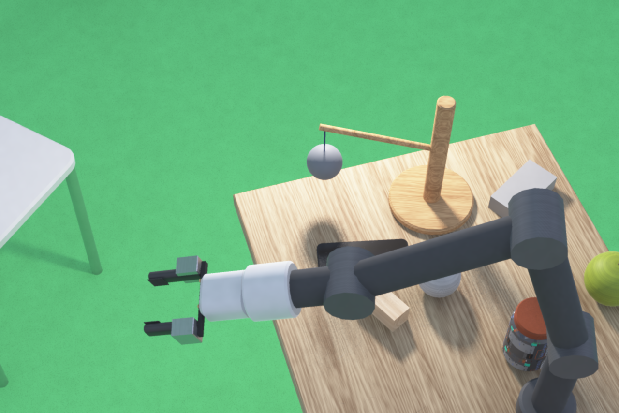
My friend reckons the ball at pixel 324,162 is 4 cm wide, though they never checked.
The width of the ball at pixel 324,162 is 6 cm.
